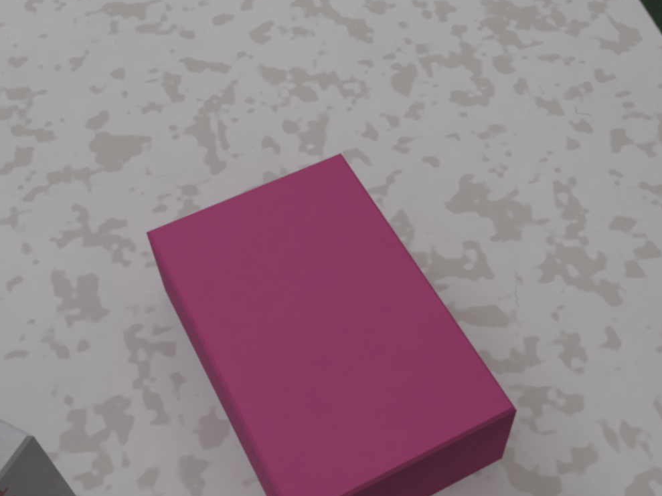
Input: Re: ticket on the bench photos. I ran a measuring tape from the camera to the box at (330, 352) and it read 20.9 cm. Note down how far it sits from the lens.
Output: From what you told me, 20.9 cm.
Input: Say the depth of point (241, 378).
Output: The depth is 20.6 cm.
